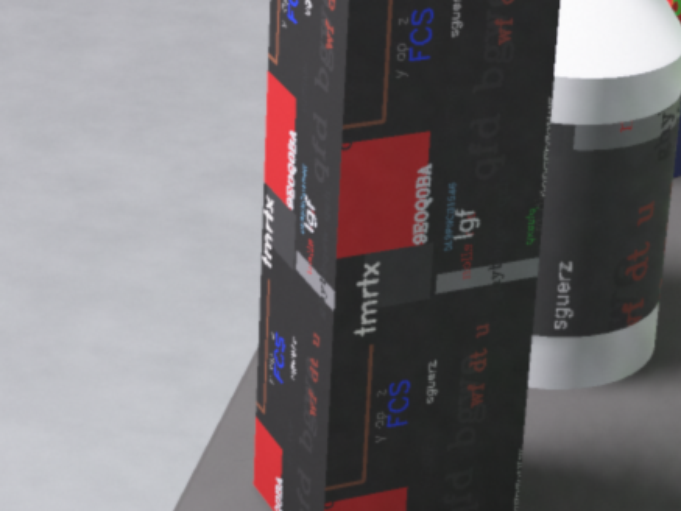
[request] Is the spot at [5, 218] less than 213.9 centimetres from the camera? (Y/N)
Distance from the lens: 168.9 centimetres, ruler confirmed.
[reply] Y.
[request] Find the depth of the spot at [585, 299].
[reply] 47.7 centimetres.
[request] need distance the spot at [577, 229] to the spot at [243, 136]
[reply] 135.2 centimetres.
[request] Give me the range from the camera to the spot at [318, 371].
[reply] 41.5 centimetres.
